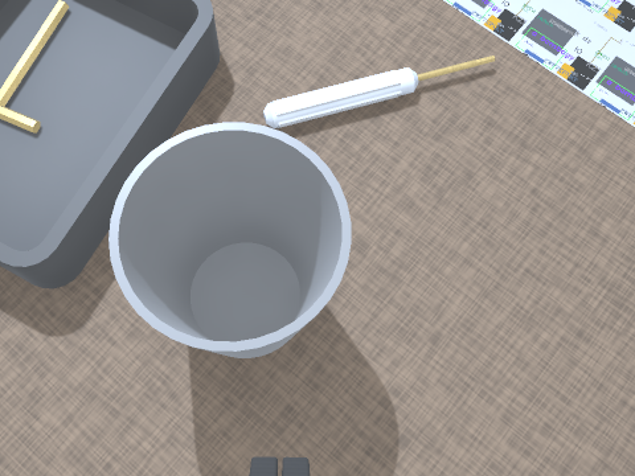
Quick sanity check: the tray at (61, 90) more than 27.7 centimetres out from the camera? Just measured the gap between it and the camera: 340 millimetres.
Yes
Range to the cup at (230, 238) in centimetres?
~31.2 centimetres
